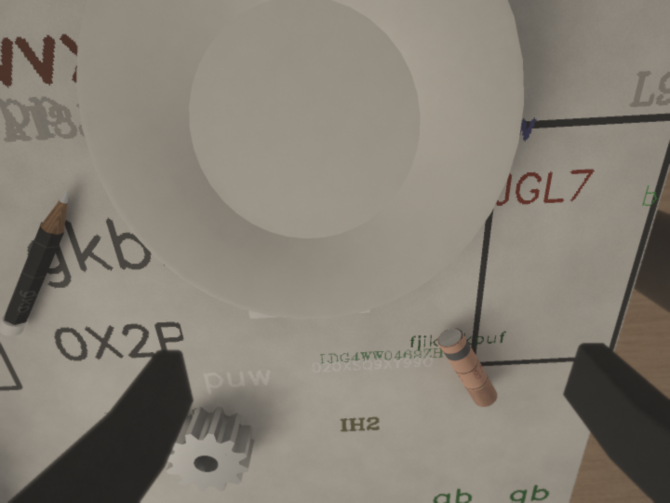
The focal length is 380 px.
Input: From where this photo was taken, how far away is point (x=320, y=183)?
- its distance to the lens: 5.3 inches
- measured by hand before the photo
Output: 5.3 inches
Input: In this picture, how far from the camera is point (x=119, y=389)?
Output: 6.9 inches
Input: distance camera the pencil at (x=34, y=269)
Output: 5.6 inches
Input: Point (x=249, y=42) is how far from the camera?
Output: 4.6 inches
